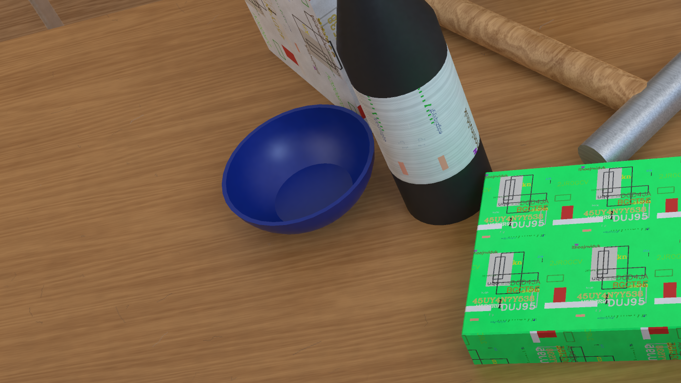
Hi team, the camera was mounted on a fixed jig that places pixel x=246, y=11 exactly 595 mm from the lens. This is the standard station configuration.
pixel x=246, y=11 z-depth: 595 mm
